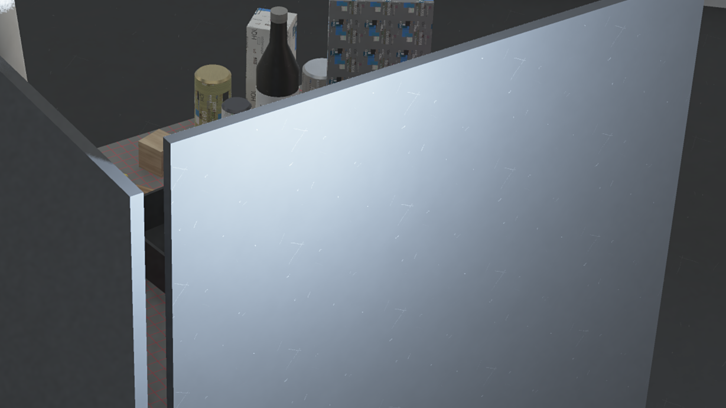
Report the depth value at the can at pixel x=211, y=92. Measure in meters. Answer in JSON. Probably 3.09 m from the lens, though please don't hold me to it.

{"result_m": 3.87}

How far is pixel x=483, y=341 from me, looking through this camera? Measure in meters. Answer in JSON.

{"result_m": 3.43}

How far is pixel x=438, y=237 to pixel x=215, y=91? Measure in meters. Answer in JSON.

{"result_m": 0.78}

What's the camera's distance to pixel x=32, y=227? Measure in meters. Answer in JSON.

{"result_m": 3.18}

